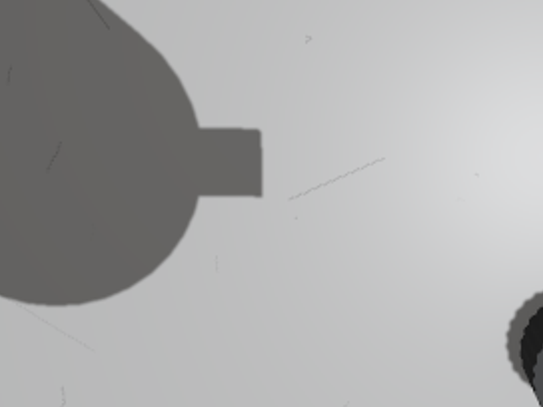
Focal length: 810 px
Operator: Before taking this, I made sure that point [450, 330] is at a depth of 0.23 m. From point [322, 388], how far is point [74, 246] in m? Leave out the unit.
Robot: 0.083
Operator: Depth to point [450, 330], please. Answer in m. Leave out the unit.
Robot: 0.23
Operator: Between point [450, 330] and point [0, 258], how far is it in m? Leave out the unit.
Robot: 0.132
